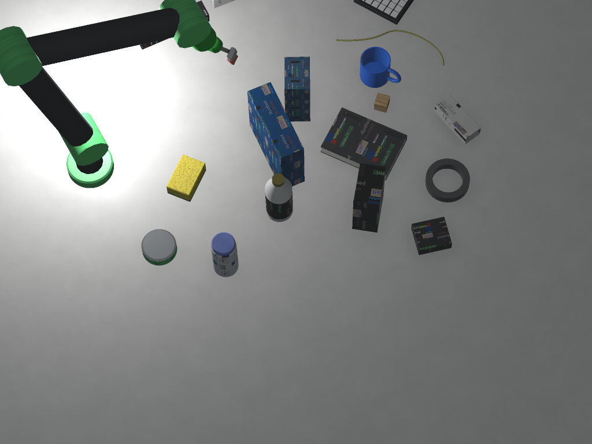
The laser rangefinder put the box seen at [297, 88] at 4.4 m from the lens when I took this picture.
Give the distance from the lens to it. Using the given value, 4.4 m.
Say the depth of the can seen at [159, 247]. It's 4.4 m away.
